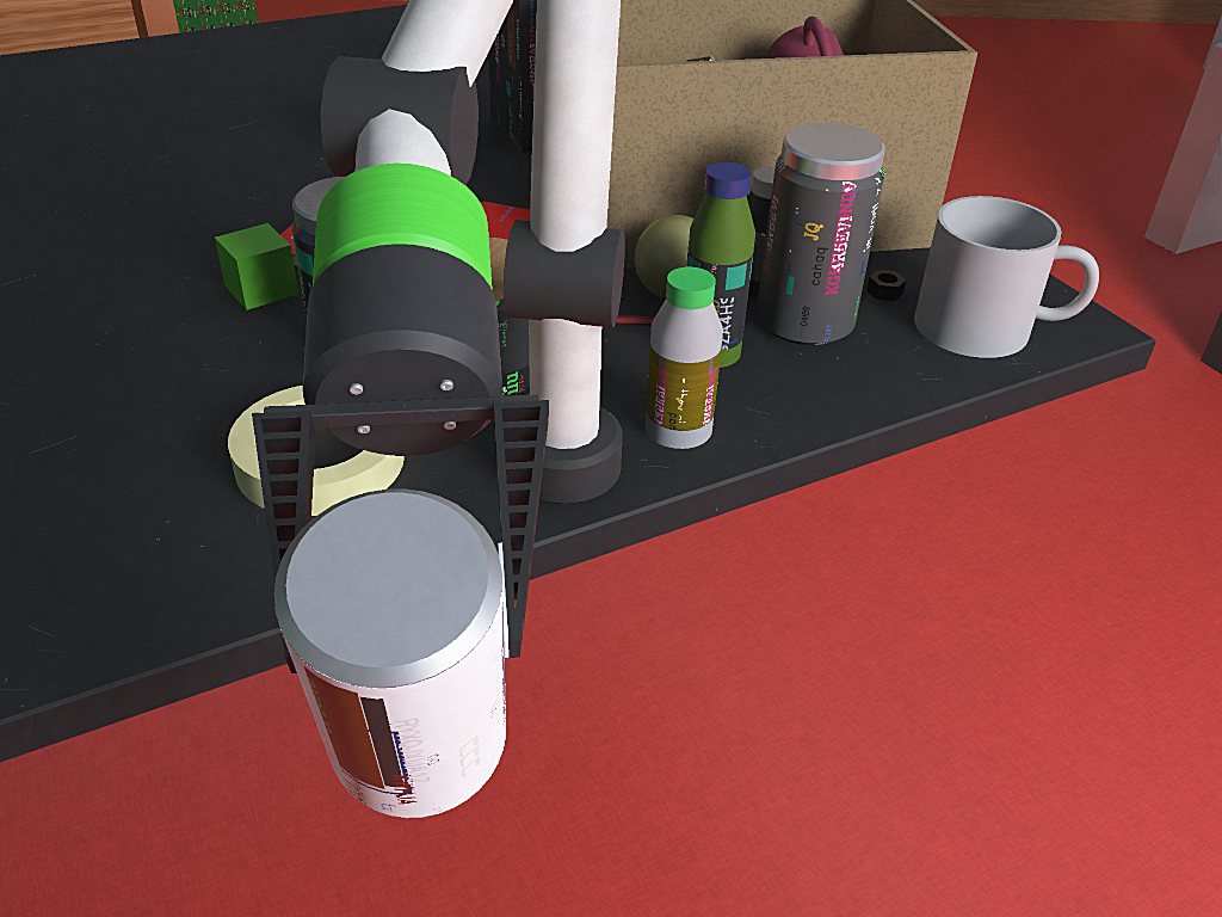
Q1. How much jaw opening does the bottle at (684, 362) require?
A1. 1.7 inches

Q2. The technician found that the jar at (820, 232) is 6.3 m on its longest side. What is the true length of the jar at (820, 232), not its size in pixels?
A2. That 6.3 m doesn't fit this picture. I'd estimate 6.3 inches.

